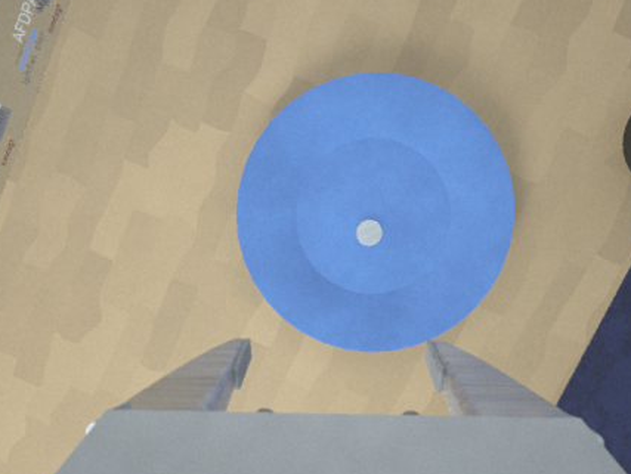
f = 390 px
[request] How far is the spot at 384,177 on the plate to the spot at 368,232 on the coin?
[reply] 2 inches
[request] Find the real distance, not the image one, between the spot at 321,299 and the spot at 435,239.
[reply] 4.6 inches
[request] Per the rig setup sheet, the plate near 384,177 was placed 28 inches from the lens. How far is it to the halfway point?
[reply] 14 inches
